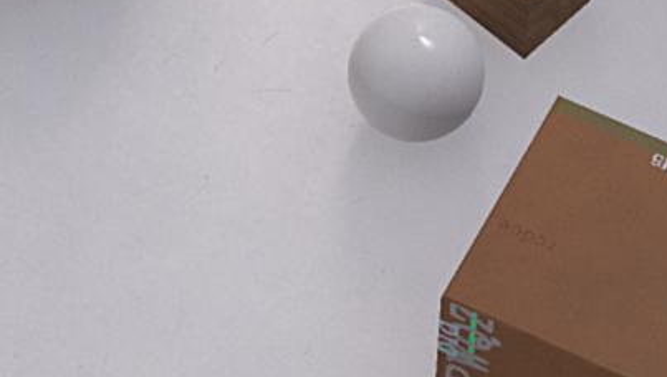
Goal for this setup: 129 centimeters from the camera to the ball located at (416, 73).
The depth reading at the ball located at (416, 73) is 103 centimeters.
